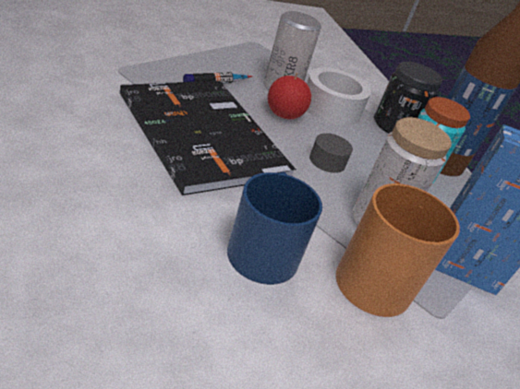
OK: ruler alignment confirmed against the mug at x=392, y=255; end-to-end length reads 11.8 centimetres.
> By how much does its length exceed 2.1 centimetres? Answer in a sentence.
It works out to 9.7 centimetres.
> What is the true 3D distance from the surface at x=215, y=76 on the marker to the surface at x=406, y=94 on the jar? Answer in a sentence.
It comes to 25.7 centimetres.
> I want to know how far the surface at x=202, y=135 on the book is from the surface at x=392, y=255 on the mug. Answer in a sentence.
It comes to 27.2 centimetres.
